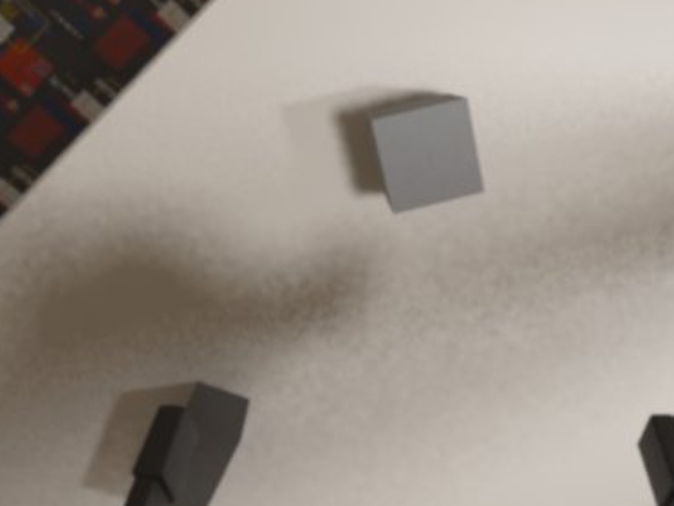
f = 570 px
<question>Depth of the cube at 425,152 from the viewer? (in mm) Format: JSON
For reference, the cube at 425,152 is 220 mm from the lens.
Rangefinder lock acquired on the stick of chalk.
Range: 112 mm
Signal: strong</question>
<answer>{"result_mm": 220}</answer>
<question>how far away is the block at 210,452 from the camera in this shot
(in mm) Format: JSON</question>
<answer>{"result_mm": 266}</answer>
